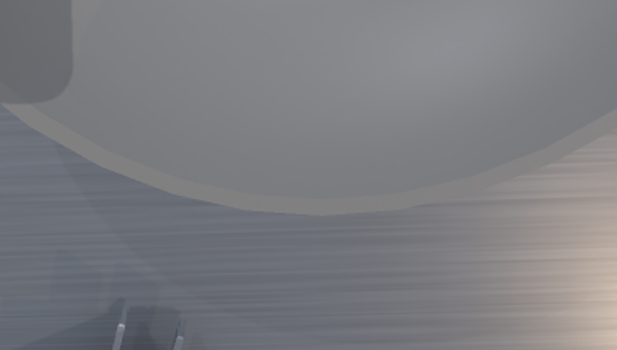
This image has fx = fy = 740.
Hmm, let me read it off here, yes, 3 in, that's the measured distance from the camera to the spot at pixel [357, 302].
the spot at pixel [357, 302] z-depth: 3 in.
